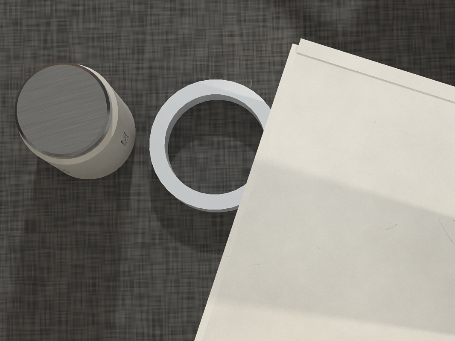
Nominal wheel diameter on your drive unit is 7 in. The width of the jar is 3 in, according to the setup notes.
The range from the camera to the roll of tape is 42 in.
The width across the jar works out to 3 in.
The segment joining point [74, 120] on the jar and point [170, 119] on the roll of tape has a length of 5 in.
